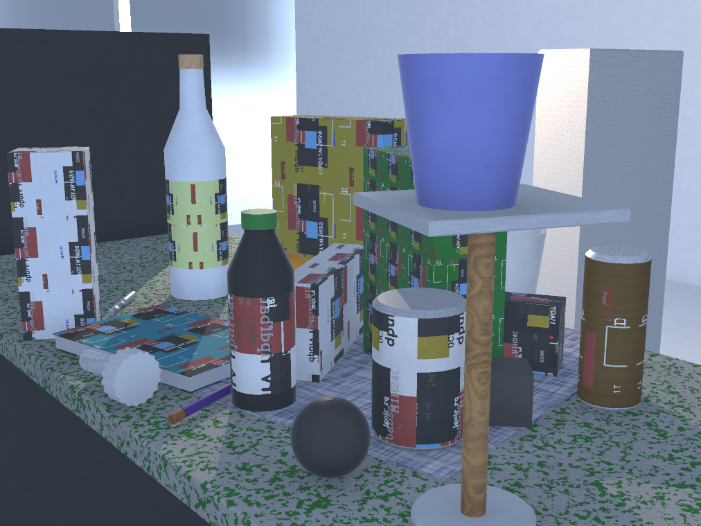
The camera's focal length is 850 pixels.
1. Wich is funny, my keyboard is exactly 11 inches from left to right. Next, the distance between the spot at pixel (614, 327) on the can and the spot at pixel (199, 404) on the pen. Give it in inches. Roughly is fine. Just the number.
14
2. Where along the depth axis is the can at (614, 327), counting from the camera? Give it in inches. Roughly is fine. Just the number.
27
